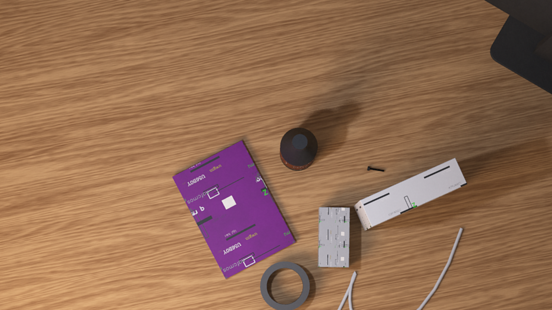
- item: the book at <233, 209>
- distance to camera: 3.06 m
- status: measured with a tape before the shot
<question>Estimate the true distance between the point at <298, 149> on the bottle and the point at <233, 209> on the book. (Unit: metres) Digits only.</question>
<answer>0.28</answer>
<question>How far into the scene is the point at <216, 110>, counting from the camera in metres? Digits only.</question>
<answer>3.09</answer>
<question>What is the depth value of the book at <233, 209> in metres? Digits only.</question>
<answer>3.06</answer>
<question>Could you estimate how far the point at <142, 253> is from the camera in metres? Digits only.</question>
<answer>3.07</answer>
